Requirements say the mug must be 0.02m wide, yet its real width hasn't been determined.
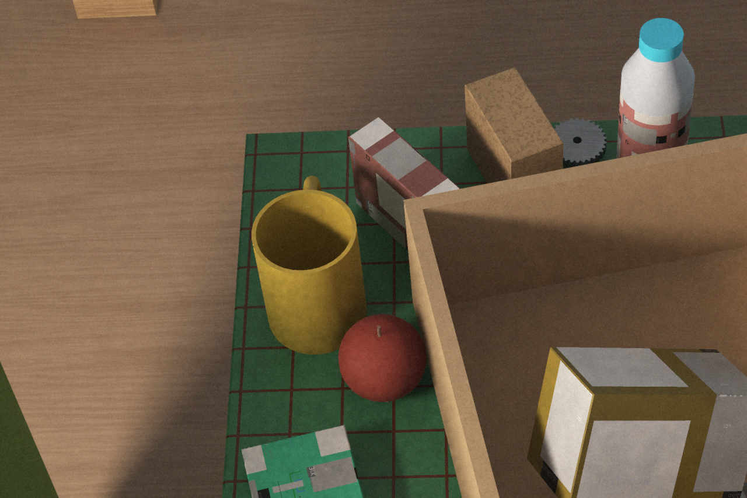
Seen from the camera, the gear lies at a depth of 1.38m.
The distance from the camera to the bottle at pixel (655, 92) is 1.27m.
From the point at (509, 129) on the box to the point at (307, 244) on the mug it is 0.17m.
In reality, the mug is 0.07m wide.
